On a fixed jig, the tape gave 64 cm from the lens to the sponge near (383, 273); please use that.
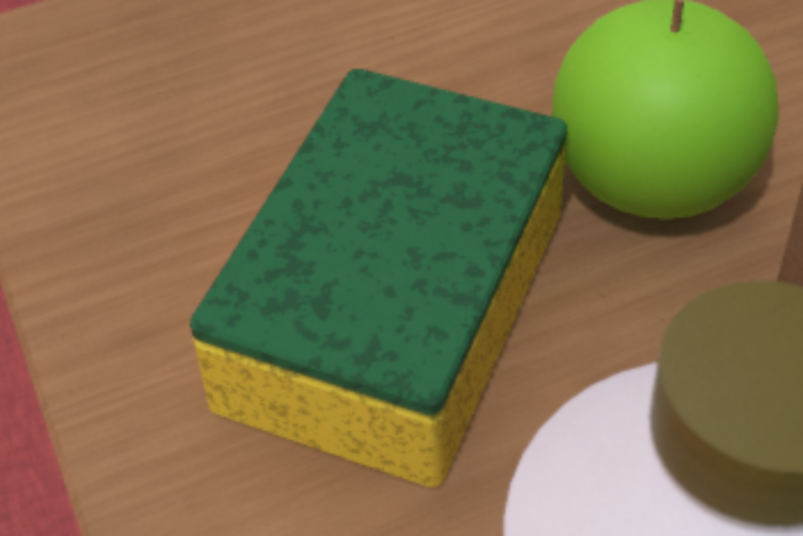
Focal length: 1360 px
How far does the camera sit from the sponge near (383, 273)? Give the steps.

Distance from the camera ≈ 64.0 cm (from the question)
No estimate is needed, so the answer is 64.0 cm.
